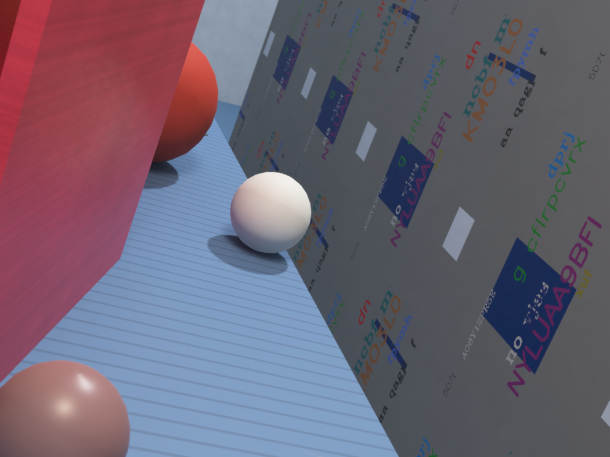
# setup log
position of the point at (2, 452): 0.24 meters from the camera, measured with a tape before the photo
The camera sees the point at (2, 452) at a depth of 0.24 meters.
